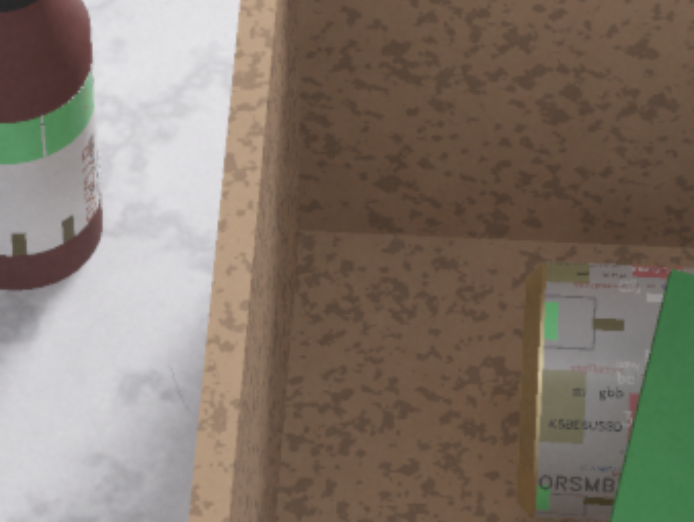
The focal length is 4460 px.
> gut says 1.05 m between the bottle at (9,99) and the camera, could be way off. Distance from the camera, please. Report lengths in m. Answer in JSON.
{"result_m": 1.16}
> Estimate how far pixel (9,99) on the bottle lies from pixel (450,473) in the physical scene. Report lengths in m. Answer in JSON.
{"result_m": 0.15}
